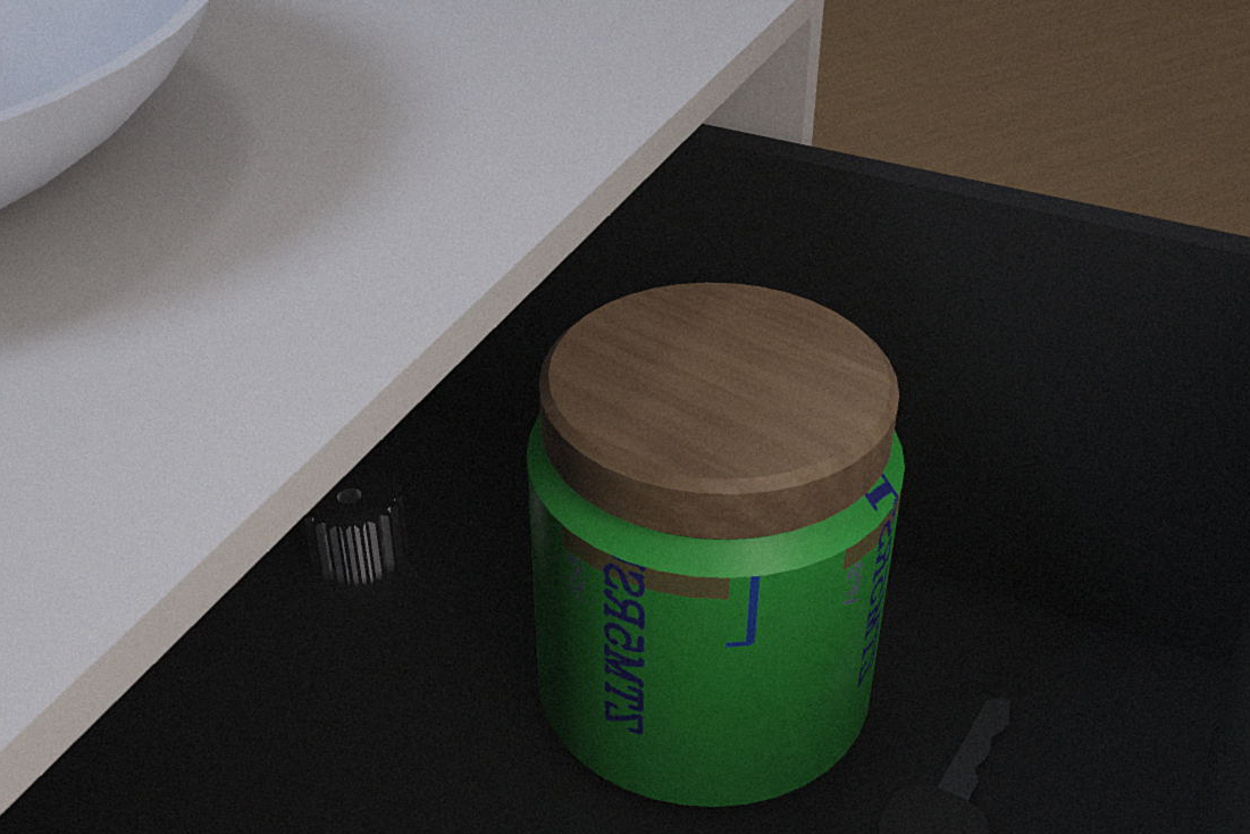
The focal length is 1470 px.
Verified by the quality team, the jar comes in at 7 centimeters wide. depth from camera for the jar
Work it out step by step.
Real span = 7.0 cm (given)
Endpoints: (531, 517), (888, 570)
Span in pixels = √((888 − 531)² + (570 − 517)²) = 361 px
Depth = focal length × real span / span in pixels = 1470 × 7.0 / 361 = 28.5 cm
